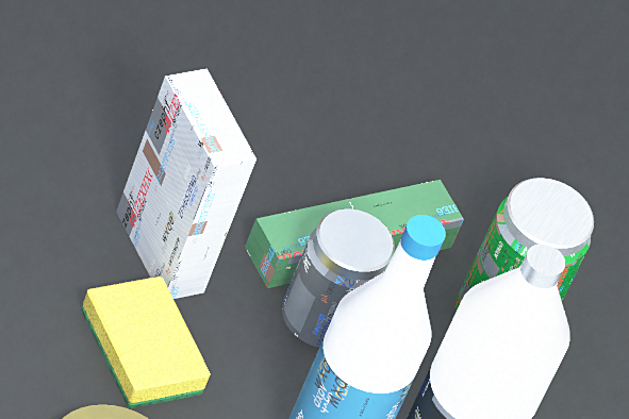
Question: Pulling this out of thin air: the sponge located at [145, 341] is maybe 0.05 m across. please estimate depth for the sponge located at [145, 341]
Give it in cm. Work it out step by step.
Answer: True size ≈ 7.2 cm
Edge pixels: (106, 360), (184, 322)
Size in pixels = √((184 − 106)² + (360 − 322)²) = 87 px
Focal length ≈ 4210 px
Distance from the camera = focal length × true size ÷ size in pixels = 4210 × 7.2 ÷ 87 = 348.4 cm
